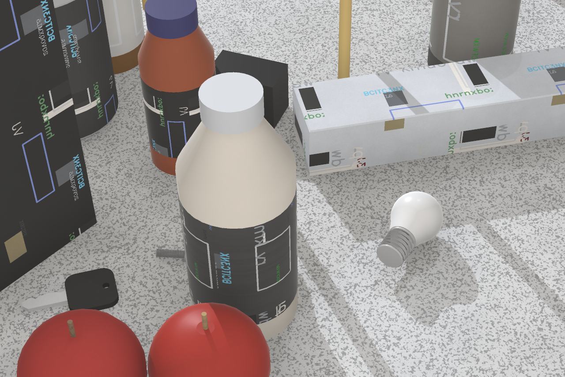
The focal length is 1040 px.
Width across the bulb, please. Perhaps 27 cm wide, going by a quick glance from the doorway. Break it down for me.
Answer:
Distance ≈ 59.4 cm
Edge pixels: (391, 210), (420, 244)
Size in pixels = √((420 − 391)² + (244 − 210)²) = 45 px
Physical size = distance × size in pixels / focal length = 59.4 × 45 / 1040 = 2.6 cm
